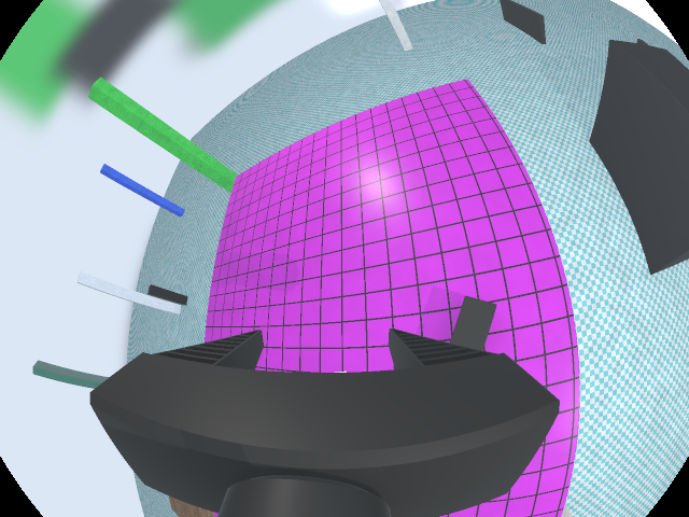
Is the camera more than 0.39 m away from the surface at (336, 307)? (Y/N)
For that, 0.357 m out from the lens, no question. N
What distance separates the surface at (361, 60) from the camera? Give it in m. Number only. 1.701
